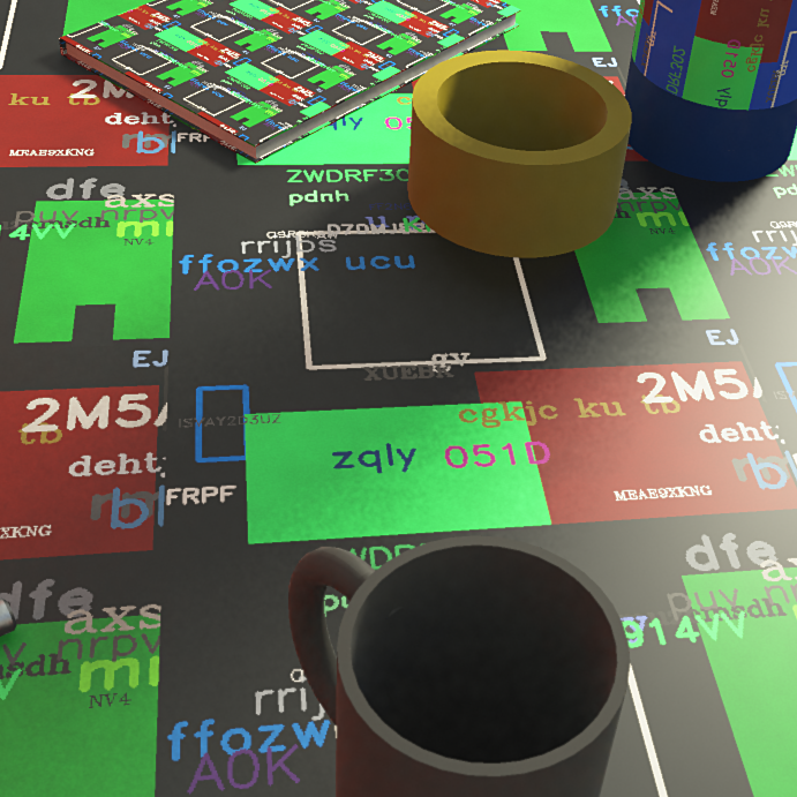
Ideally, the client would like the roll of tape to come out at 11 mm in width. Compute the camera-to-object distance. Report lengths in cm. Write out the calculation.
Actual size ≈ 9.4 cm
Edge pixels: (409, 148), (624, 159)
Size in pixels = √((624 - 409)² + (159 - 148)²) = 215 px
Focal length ≈ 1340 px
Depth = focal length × actual size / size in pixels = 1340 × 9.4 / 215 = 58.6 cm
